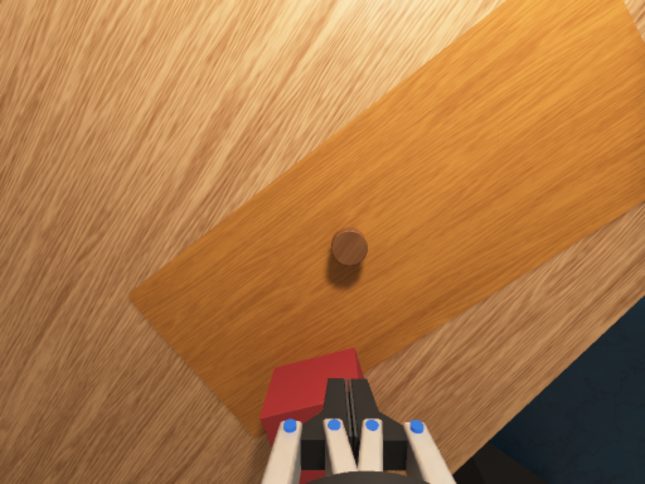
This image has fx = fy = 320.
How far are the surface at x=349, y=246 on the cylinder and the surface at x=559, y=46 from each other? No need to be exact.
roughly 27 cm

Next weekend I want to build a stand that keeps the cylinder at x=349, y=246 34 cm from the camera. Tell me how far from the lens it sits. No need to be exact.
The camera is 33 cm from the cylinder at x=349, y=246.

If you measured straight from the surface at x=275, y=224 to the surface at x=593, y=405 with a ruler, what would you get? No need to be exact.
It's about 152 cm.

